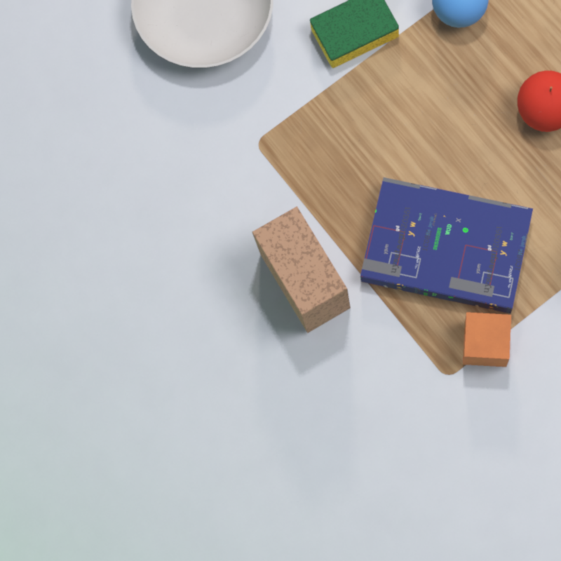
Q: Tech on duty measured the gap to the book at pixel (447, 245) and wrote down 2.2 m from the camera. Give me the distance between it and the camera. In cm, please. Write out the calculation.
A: Depth = 220.0 cm (as stated)
So the depth is 220.0 cm.
